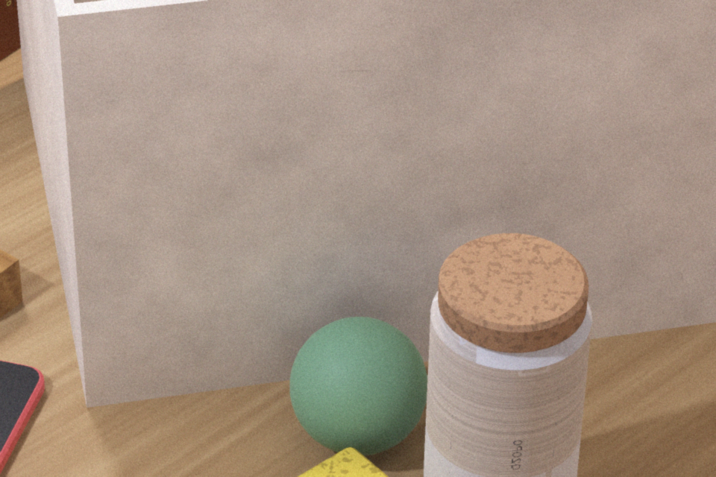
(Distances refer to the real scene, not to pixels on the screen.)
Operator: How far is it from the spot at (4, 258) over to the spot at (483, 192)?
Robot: 238 mm.
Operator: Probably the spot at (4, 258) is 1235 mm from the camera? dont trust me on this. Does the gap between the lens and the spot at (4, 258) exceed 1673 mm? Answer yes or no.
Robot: No.
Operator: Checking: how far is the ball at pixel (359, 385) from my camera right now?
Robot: 1122 mm.
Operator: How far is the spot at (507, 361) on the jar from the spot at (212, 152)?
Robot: 168 mm.
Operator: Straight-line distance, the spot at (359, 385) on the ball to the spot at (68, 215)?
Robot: 150 mm.
